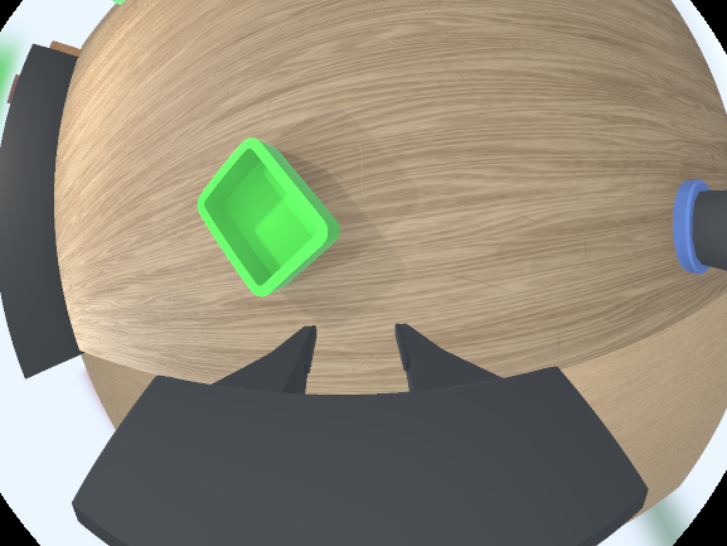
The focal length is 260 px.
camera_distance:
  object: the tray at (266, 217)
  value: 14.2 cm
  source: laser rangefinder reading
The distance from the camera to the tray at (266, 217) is 14.2 cm.
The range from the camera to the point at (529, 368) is 13.2 cm.
